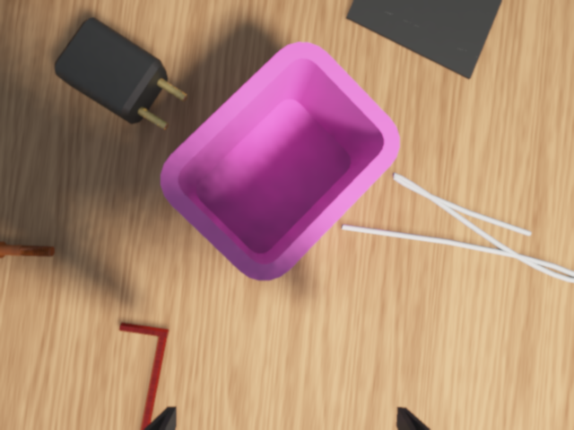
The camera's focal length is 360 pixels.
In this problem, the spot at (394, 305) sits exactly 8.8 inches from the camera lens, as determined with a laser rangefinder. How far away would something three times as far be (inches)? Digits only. 26.4
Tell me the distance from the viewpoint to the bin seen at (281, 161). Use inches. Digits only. 8.5
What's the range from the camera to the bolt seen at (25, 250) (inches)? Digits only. 7.7
